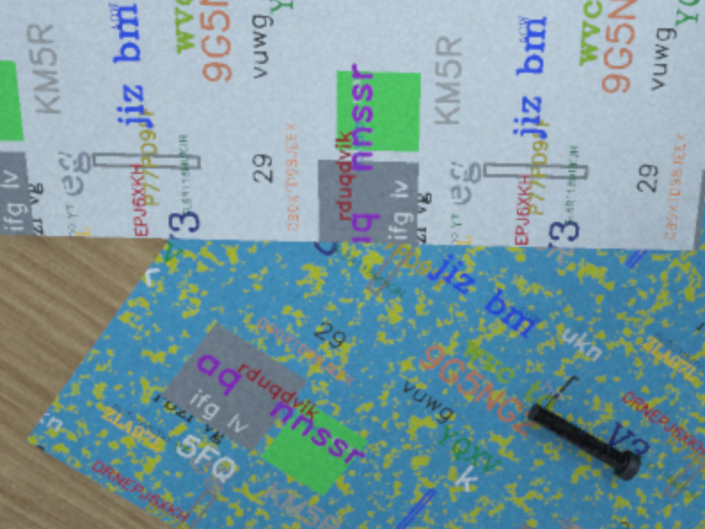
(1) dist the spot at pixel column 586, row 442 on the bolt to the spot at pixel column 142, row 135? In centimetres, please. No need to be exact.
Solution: 22
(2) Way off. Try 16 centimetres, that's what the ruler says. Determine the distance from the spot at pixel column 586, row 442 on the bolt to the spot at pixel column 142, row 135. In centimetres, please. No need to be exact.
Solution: 16
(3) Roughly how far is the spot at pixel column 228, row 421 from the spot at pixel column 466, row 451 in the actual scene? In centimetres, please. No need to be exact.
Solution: 7
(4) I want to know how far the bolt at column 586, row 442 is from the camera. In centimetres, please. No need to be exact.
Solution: 31
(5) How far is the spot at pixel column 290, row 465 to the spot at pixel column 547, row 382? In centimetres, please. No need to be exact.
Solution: 9
